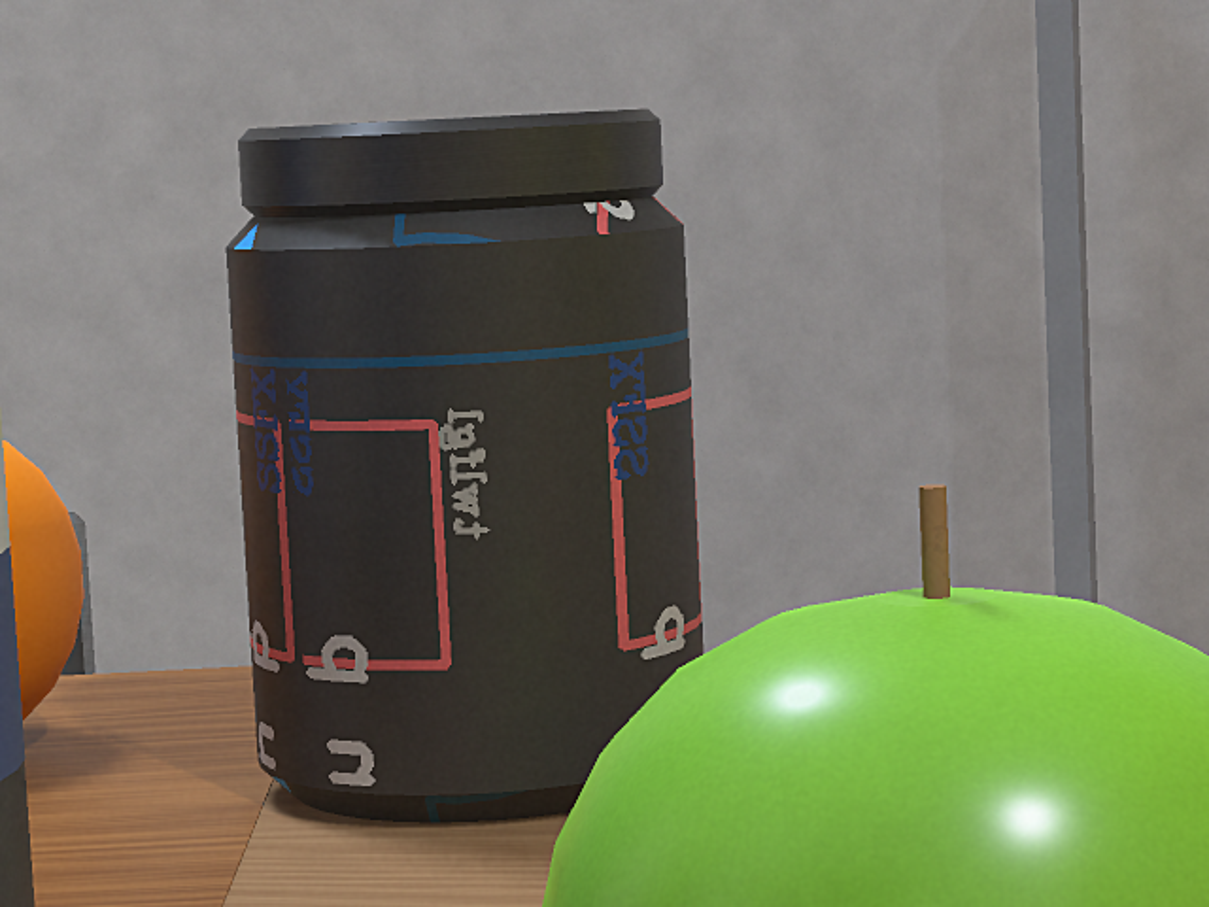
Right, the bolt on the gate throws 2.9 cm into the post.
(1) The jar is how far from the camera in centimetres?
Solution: Looks like 50.8 cm.
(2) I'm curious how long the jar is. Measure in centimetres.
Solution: Roughly 11.5 cm at its longest.
